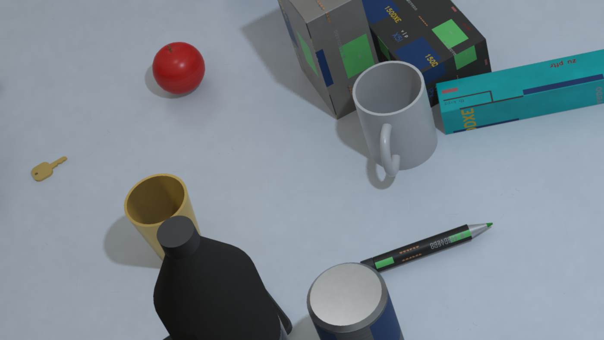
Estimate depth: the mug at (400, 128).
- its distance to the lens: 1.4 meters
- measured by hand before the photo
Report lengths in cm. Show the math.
Depth = 140.0 cm (given)
Answer: 140.0 cm
